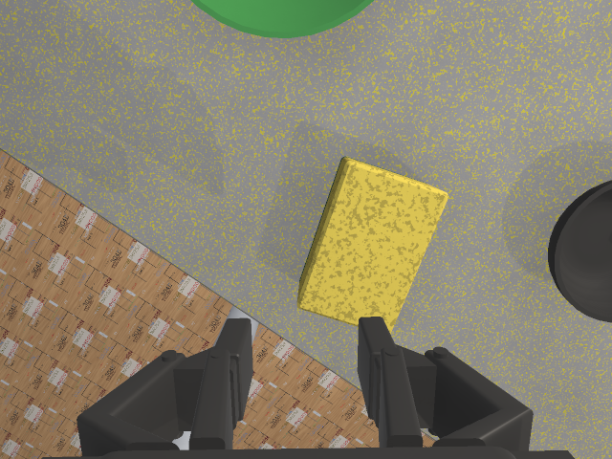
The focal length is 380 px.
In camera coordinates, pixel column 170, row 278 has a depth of 1.123 m.
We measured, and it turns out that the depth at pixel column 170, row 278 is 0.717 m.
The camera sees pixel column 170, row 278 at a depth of 0.717 m.
